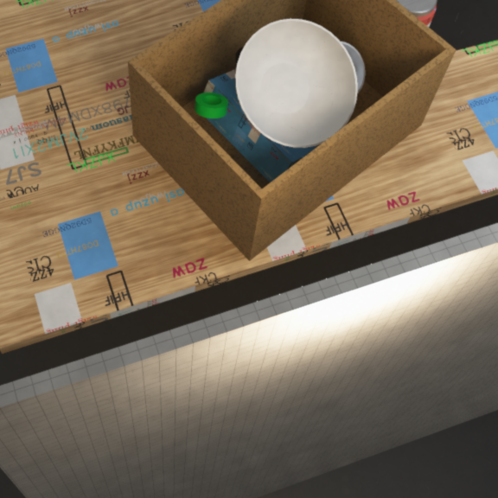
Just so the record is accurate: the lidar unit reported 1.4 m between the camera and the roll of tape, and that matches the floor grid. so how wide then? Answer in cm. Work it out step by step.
Depth = 140.0 cm (from the question)
Edges: (195, 105), (226, 105)
Span in pixels = 226 - 195 = 31 px
Focal length: about 890 px
Real span = depth * span in pixels / focal length = 140.0 * 31 / 890 = 4.9 cm
